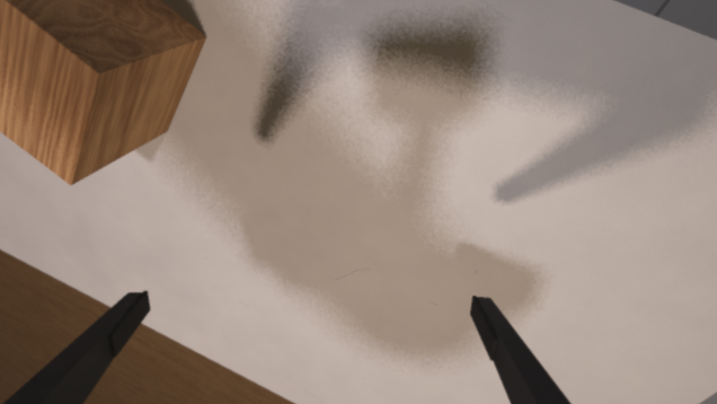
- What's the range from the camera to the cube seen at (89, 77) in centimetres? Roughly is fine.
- 14cm
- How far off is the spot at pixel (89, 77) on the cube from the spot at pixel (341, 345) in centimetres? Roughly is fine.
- 19cm
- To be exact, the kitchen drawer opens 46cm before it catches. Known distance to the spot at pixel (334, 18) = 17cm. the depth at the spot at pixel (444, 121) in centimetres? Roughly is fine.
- 18cm
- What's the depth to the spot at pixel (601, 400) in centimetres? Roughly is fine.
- 22cm
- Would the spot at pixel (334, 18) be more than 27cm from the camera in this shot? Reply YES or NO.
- NO
